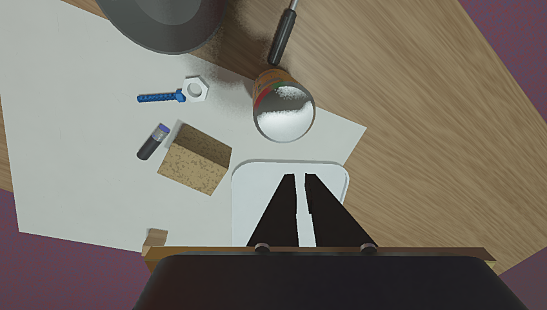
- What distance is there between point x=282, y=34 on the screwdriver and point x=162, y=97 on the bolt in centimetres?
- 18.7 cm.
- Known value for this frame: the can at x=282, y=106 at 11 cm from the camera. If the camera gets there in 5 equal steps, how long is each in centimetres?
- 2.2 cm.
